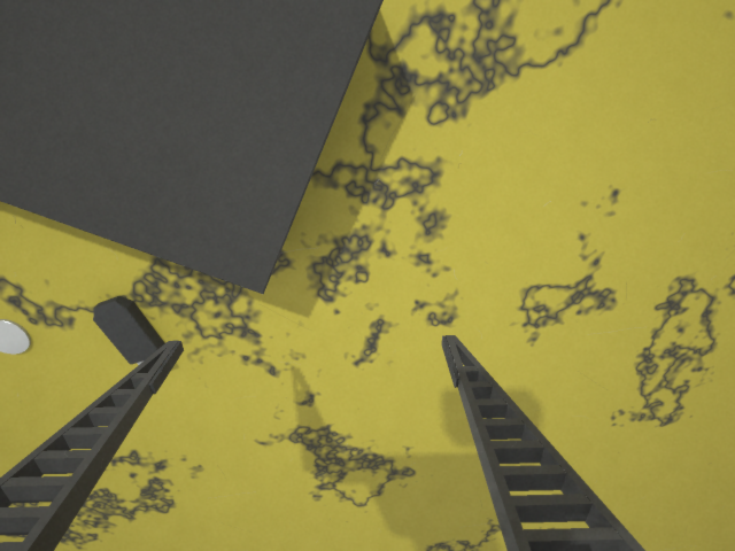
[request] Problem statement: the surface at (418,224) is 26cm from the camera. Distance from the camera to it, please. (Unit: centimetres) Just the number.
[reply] 26
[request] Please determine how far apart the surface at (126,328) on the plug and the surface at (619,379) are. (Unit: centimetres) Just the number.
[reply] 39.5
